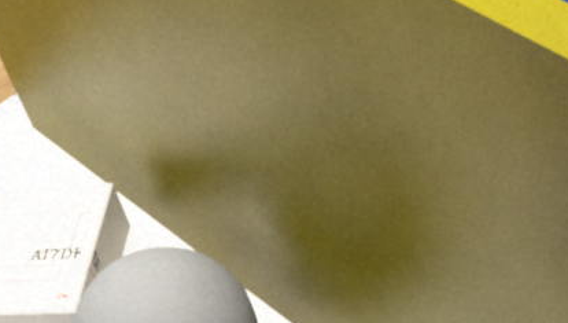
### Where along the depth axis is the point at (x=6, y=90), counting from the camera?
177.8 cm

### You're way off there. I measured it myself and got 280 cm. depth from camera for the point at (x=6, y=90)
280 cm

